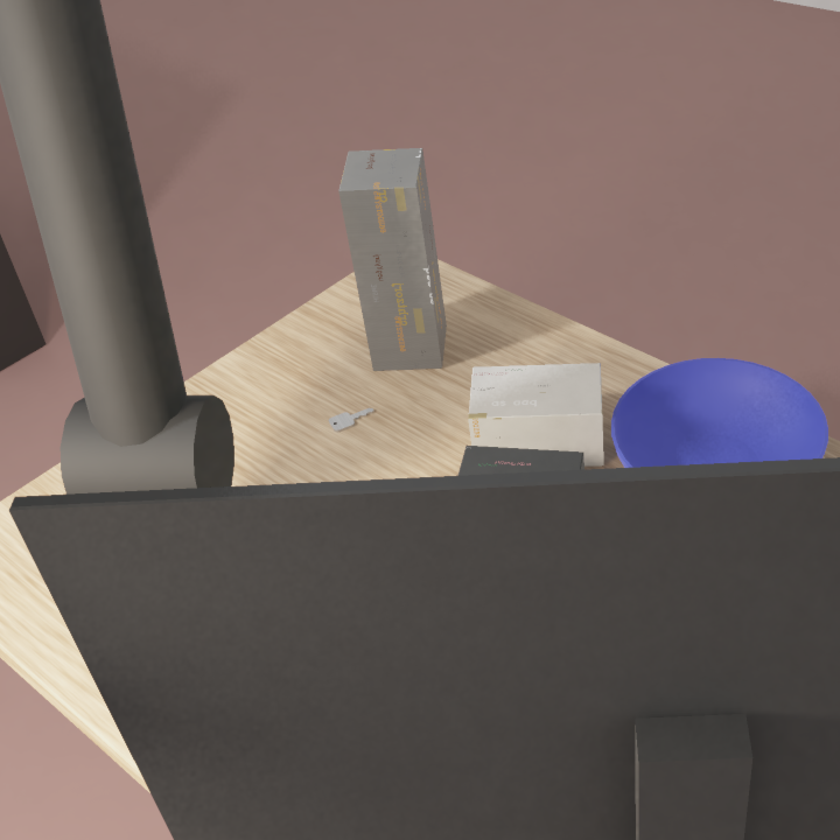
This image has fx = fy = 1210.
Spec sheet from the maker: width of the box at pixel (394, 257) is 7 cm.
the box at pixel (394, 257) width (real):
7 cm
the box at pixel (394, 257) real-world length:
19 cm
